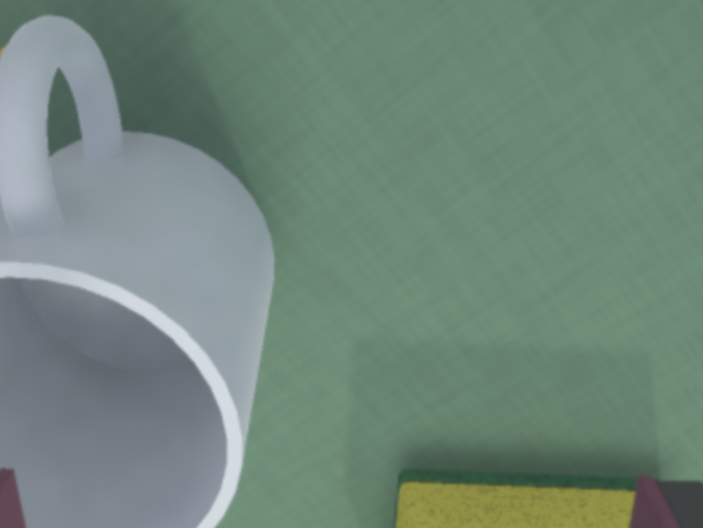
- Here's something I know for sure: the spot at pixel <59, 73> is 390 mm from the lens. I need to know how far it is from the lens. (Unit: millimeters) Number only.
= 390
